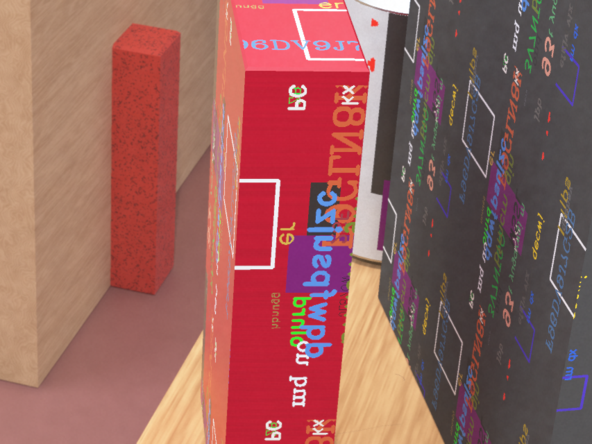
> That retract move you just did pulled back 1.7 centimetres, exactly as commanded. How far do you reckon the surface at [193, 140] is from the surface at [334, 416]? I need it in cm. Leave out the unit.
184.3
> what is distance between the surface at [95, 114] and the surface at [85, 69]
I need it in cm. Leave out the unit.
8
